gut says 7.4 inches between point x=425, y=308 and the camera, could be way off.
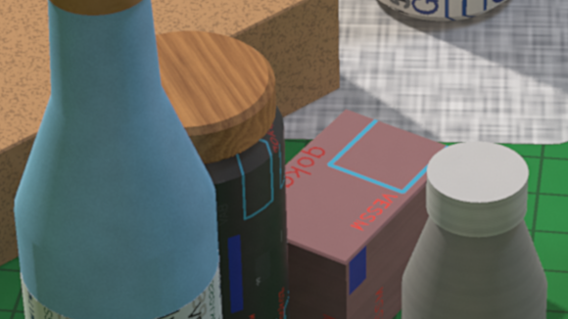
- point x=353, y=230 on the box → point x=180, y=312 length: 5.8 inches.
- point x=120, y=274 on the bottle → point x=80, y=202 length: 1 inch.
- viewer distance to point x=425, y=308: 32 inches.
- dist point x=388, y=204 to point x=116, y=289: 7.3 inches.
